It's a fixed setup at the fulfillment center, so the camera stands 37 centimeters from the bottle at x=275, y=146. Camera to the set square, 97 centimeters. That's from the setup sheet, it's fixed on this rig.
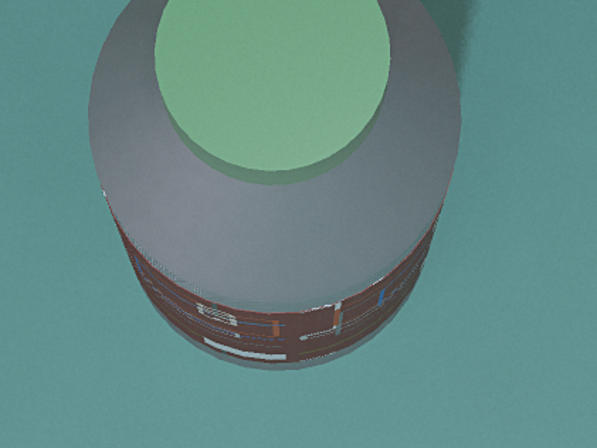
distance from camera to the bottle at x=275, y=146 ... 37 centimeters
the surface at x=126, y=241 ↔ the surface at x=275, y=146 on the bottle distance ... 7 centimeters
